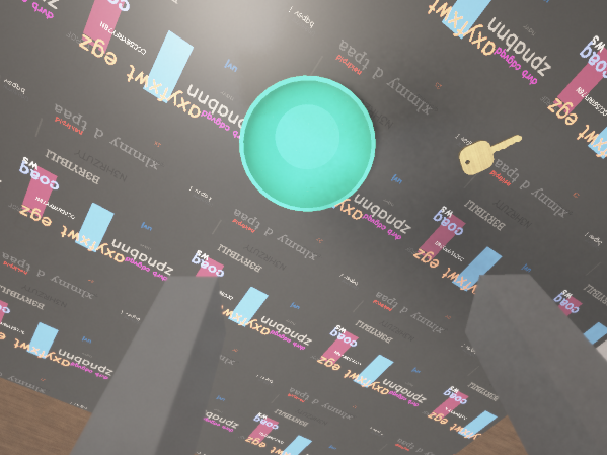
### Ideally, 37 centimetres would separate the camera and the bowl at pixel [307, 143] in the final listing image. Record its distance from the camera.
roughly 31.8 centimetres

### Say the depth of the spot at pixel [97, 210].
roughly 35.1 centimetres

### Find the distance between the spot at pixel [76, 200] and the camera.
roughly 34.7 centimetres

